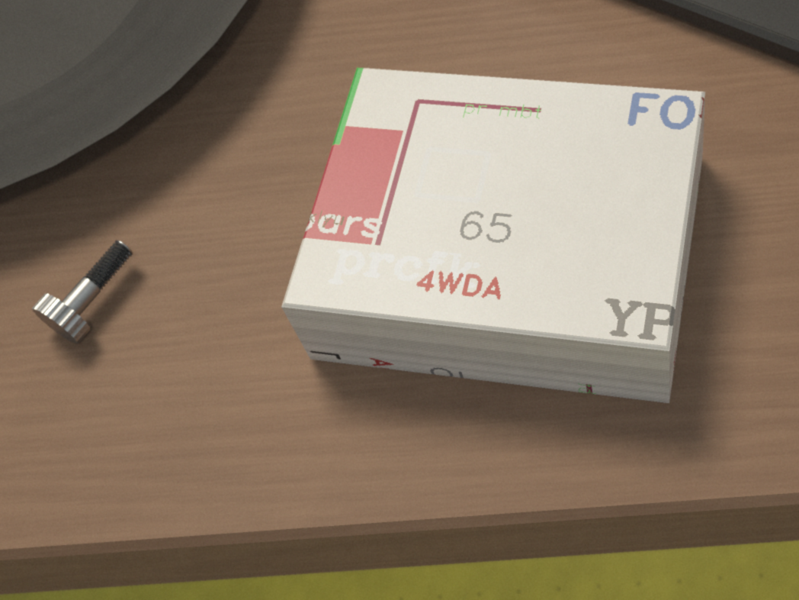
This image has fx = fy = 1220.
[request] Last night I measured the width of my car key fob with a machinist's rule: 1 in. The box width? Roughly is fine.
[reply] Approximately 4 in.
